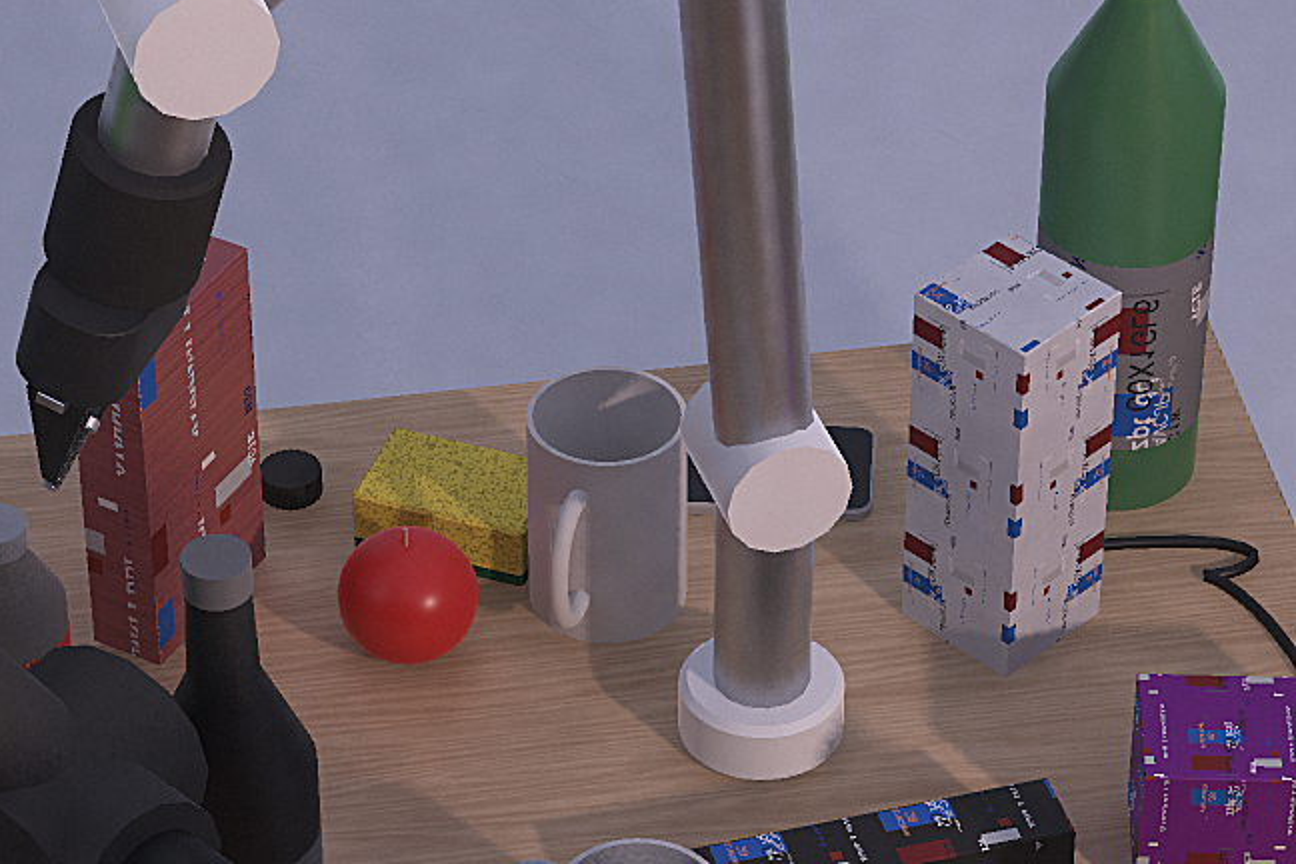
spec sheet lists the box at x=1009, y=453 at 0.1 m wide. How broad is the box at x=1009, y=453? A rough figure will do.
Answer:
0.1 m.
